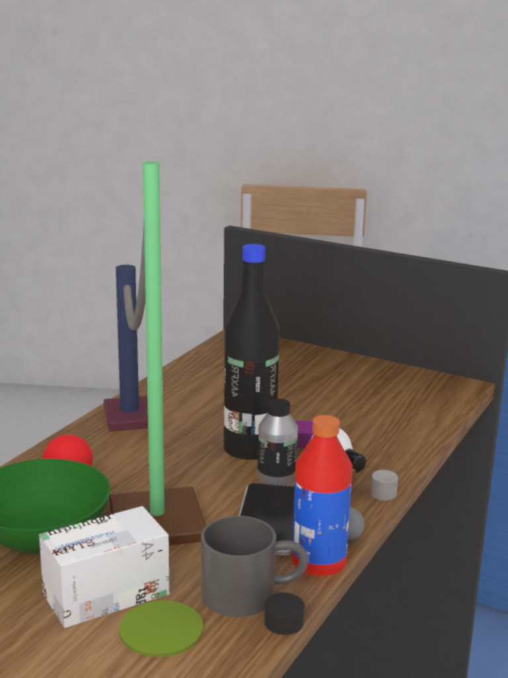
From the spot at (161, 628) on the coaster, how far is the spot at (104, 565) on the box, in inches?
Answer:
4
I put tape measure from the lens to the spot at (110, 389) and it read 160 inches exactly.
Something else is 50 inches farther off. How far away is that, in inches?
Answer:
210
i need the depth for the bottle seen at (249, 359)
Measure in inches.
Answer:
56
